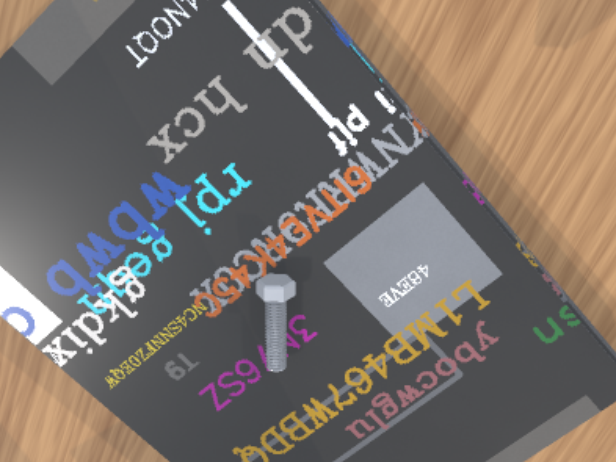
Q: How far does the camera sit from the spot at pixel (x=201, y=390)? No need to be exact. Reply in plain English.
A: 24cm.
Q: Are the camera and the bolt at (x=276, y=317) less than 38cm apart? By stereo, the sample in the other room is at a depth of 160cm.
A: yes
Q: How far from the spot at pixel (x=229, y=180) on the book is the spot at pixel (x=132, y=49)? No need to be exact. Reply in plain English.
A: 4cm or so.
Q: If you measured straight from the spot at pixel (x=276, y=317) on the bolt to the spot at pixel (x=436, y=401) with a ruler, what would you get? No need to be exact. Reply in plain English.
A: They're about 6cm apart.
